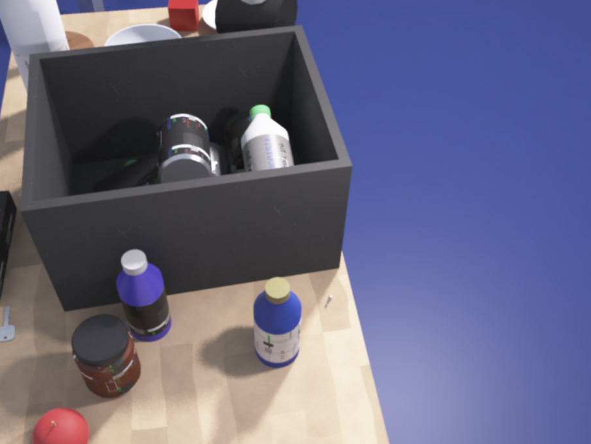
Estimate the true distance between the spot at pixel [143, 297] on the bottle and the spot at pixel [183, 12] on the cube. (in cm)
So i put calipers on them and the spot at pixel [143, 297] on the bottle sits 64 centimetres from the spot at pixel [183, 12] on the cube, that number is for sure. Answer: 64 centimetres
